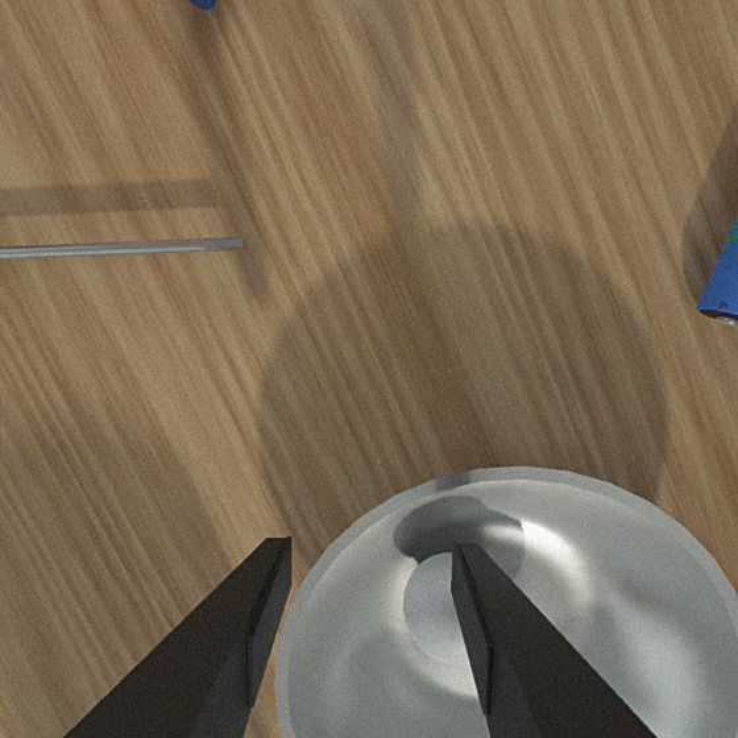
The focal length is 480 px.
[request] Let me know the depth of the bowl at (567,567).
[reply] about 13.4 centimetres
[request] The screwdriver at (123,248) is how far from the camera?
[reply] about 12.3 centimetres
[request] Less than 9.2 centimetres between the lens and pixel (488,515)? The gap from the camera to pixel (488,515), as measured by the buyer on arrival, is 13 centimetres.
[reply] no
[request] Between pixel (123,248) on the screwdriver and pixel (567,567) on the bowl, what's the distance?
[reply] about 14.5 centimetres
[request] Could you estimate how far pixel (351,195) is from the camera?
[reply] about 12.7 centimetres
